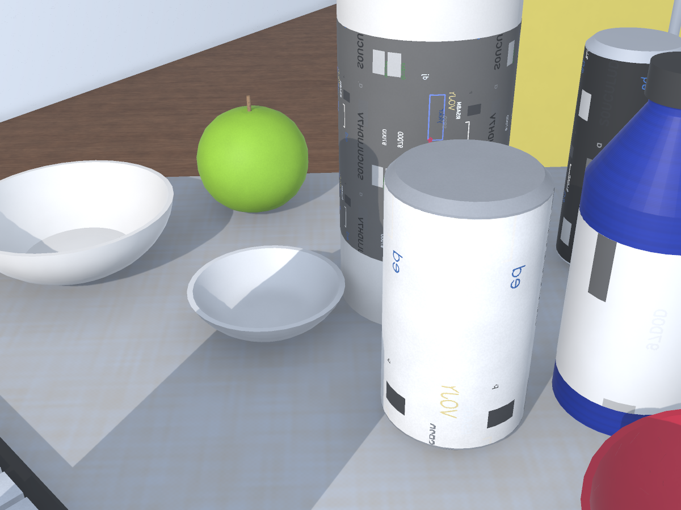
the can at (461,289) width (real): 6 centimeters
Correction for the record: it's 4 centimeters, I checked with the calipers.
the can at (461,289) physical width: 4 centimeters
